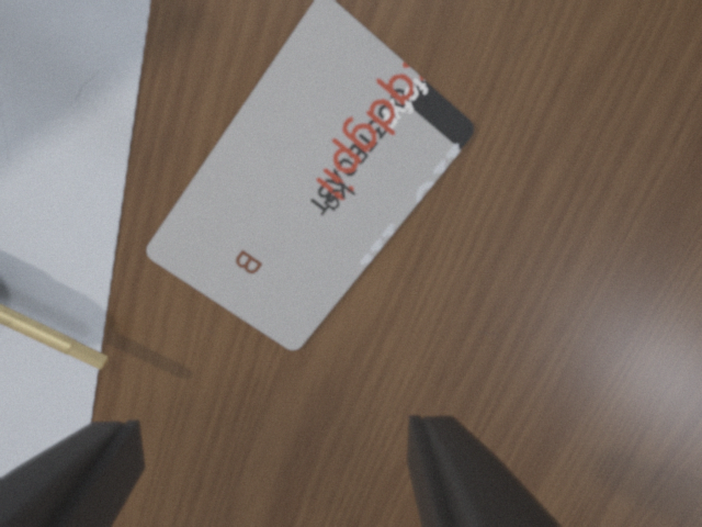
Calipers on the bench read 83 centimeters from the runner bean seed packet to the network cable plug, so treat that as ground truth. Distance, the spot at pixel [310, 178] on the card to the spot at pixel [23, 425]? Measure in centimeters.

The distance is about 12 centimeters.

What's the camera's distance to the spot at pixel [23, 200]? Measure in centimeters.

Depth: 13 centimeters.

